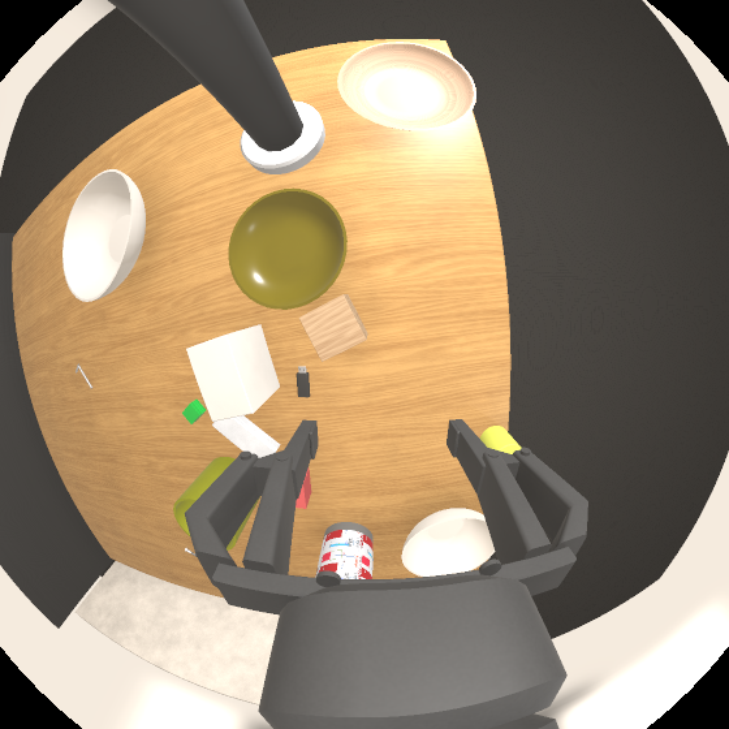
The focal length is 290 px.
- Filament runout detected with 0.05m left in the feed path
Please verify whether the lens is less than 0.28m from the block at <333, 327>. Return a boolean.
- True
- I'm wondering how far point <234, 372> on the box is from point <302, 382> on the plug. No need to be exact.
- 0.08m.
